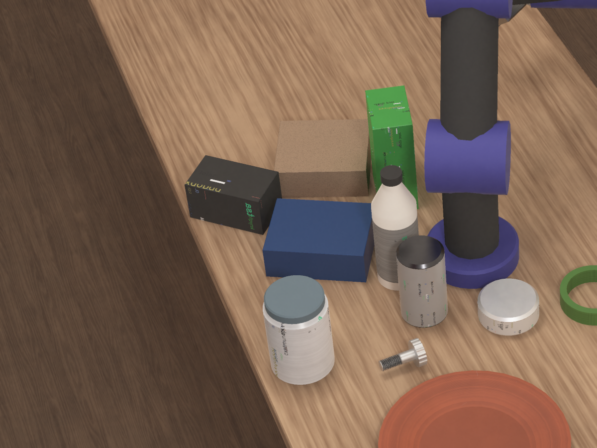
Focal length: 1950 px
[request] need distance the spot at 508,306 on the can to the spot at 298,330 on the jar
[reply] My estimate is 31cm.
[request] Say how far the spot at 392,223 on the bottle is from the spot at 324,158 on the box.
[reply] Approximately 27cm.
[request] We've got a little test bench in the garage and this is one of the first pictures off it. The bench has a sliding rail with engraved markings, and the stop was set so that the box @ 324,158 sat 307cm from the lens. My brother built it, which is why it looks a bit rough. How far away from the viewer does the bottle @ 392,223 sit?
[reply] Depth: 282cm.
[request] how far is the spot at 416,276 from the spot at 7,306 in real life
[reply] I get 140cm.
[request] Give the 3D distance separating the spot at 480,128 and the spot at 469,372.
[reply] It comes to 35cm.
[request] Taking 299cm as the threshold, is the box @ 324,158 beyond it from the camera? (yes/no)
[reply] Yes.
